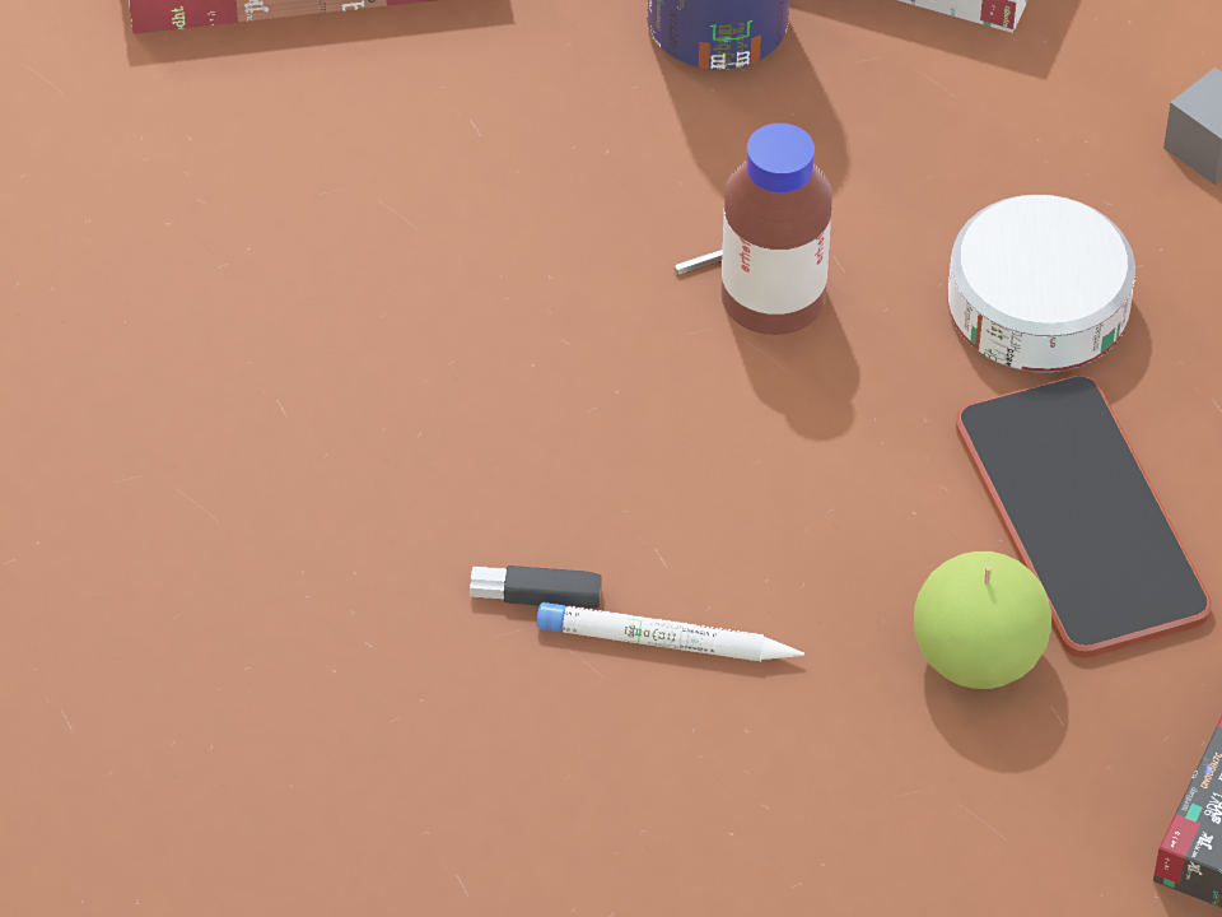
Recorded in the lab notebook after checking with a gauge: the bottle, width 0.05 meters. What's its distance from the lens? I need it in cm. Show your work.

Actual size ≈ 5.0 cm (from the question)
Edge pixels: (723, 226), (828, 231)
Size in pixels = √((828 − 723)² + (231 − 226)²) = 105 px
Focal length ≈ 4580 px
Distance from the camera = focal length × actual size / size in pixels = 4580 × 5.0 / 105 = 218.1 cm
